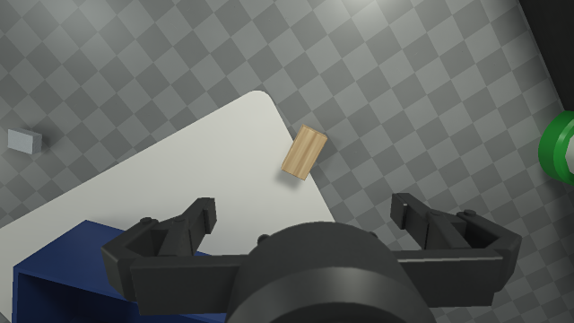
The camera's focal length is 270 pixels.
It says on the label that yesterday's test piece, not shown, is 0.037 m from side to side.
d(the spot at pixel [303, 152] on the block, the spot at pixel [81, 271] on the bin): 0.249 m.
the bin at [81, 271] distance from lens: 0.263 m.
